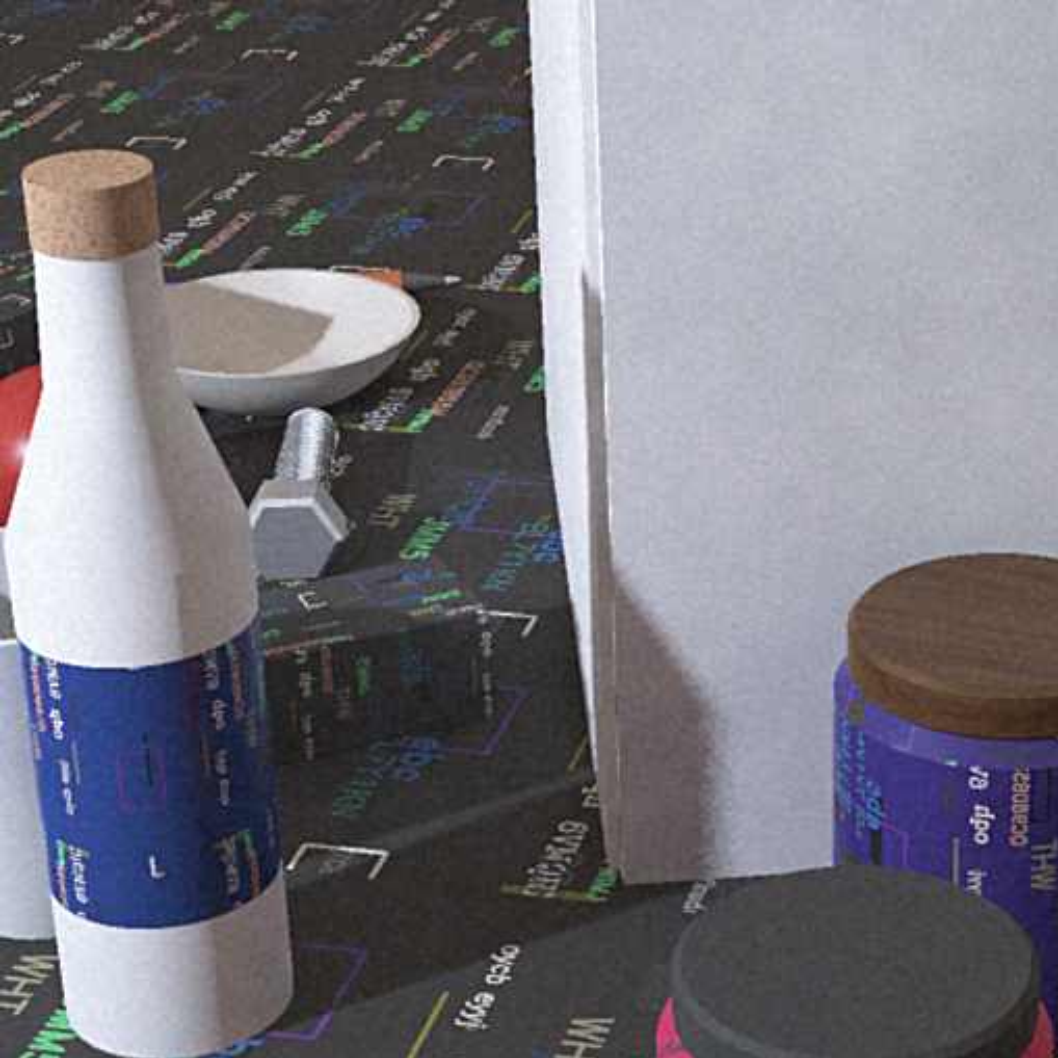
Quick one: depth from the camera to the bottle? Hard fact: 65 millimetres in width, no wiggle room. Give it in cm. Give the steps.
Physical span = 6.5 cm, as given
Opposite edges: (16, 616), (255, 592)
Span in pixels = sqrt((255 - 16)^2 + (616 - 592)^2) = 240 px
Focal length: about 3020 px
Depth = focal length * physical span / span in pixels = 3020 * 6.5 / 240 = 81.8 cm
